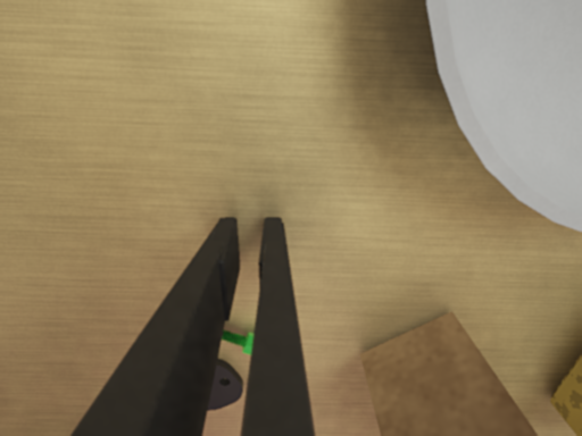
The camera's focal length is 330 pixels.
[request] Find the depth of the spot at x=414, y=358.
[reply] 10.6 centimetres.
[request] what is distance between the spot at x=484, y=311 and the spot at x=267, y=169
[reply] 8.9 centimetres.
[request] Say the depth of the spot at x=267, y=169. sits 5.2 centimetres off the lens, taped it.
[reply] 5.2 centimetres.
